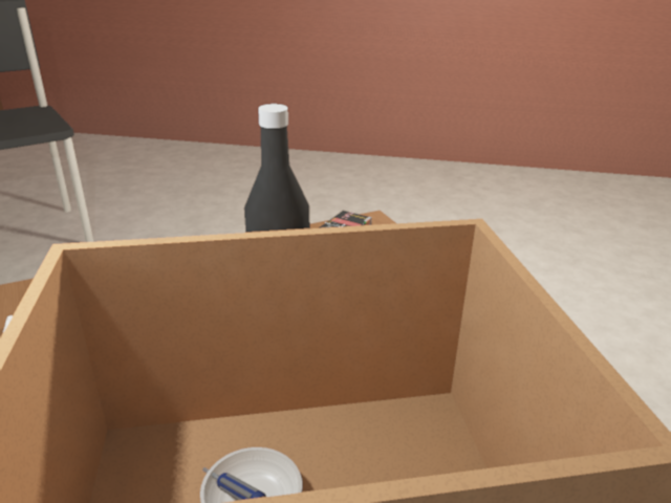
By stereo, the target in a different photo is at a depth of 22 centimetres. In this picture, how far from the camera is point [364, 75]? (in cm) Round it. around 299 centimetres
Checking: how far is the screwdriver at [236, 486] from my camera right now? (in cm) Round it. around 48 centimetres
